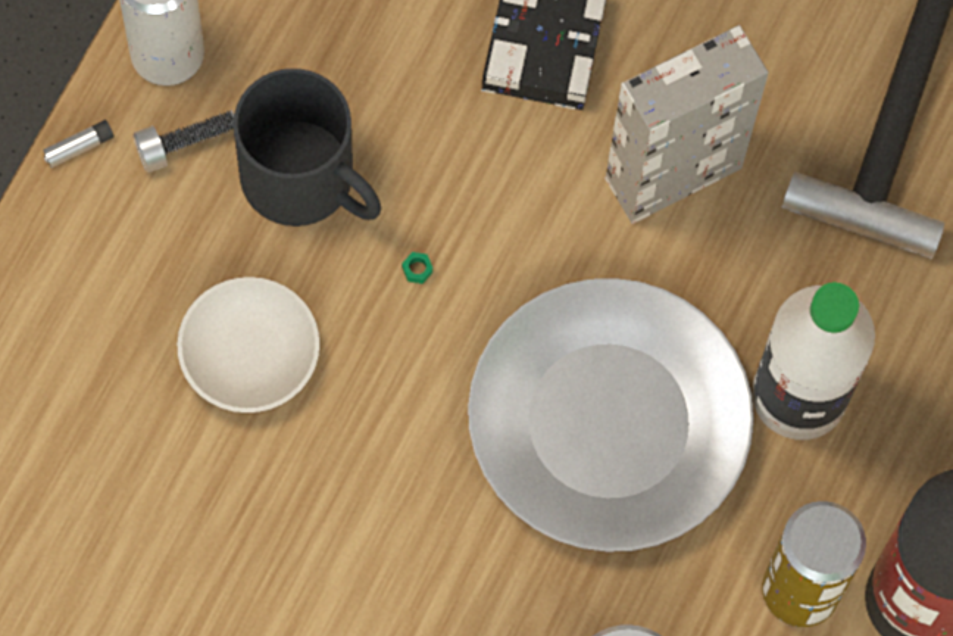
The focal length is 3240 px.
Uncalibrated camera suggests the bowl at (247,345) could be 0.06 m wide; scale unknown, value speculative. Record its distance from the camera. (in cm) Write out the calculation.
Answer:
Real span ≈ 9.6 cm
Edges: (178, 344), (318, 344)
Span in the image = 318 - 178 = 140 px
Depth = focal length · real span / span in the image = 3240 · 9.6 / 140 = 222.2 cm
